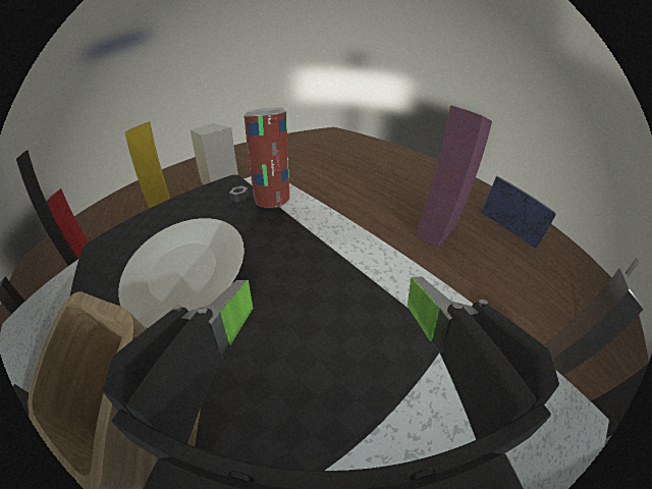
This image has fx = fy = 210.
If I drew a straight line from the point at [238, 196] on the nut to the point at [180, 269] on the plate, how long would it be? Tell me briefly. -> About 14.8 centimeters, straight-line.
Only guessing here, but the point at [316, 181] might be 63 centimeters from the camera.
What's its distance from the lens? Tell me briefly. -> Roughly 249.5 centimeters from the viewpoint.
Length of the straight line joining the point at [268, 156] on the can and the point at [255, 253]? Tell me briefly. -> approx 11.7 centimeters
